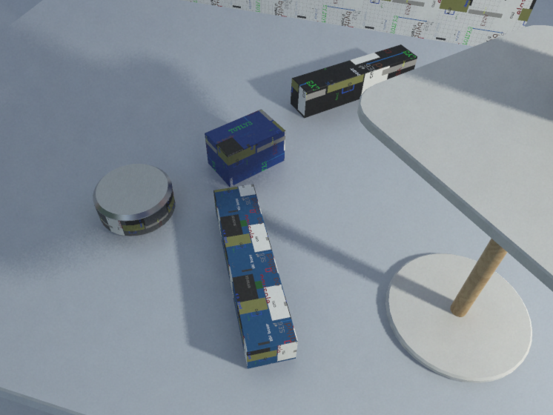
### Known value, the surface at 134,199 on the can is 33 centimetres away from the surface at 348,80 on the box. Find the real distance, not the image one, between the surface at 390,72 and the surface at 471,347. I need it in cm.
about 41 centimetres

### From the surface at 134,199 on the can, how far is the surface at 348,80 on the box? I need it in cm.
33 centimetres

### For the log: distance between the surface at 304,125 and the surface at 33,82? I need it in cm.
about 40 centimetres

